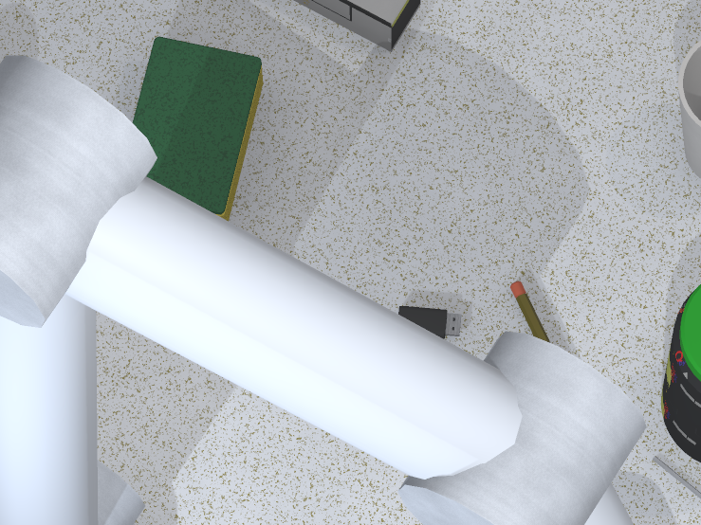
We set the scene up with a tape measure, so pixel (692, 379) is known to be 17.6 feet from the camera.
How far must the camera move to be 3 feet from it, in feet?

14.6

